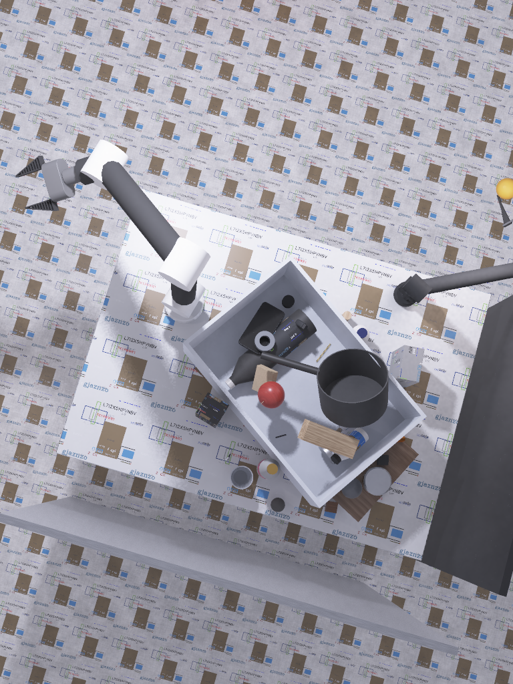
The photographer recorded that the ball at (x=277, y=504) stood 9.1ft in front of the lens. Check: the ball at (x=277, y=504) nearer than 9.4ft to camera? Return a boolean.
true
